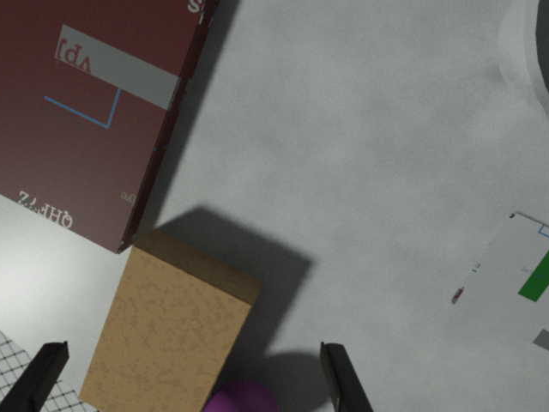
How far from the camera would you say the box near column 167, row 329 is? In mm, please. 229 mm.
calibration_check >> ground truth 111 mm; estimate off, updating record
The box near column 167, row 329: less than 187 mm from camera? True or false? True.
